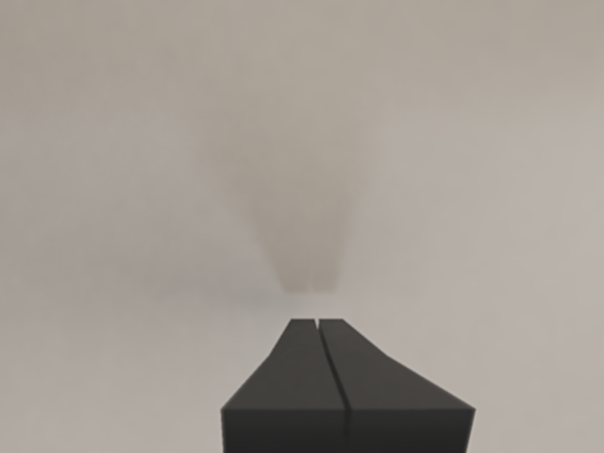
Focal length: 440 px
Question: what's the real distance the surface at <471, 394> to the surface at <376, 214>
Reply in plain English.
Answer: They're about 6.4 centimeters apart.

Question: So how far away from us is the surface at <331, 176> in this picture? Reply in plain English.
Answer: 10.4 centimeters, roughly.

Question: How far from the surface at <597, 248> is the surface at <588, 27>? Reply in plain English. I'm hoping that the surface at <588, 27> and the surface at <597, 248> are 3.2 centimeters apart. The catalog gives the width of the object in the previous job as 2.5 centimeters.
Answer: roughly 5.3 centimeters

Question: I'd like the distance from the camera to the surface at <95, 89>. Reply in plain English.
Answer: Roughly 9.4 centimeters.

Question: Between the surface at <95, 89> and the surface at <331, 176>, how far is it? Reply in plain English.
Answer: It comes to 5.6 centimeters.

